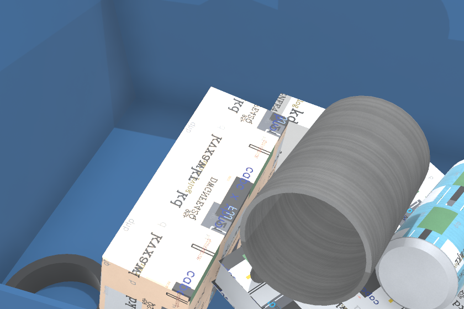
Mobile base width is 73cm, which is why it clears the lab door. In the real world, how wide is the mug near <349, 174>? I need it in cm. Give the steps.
Distance ≈ 55.1 cm
Edge pixels: (278, 167), (394, 232)
Apparent size = √((394 − 278)² + (232 − 167)²) = 133 px
Focal length ≈ 980 px
Actual size = distance × apparent size / focal length = 55.1 × 133 / 980 = 7.5 cm
